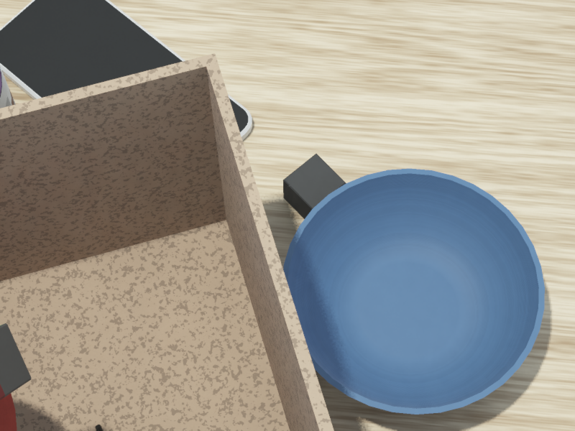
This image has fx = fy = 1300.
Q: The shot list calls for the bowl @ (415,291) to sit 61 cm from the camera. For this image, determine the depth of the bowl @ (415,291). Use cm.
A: 70.6 cm.
